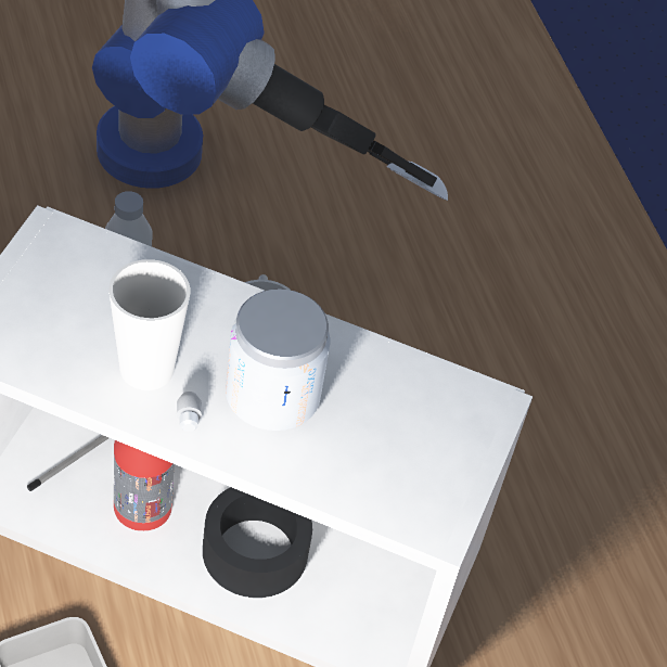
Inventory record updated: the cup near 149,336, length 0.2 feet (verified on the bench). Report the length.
0.2 feet
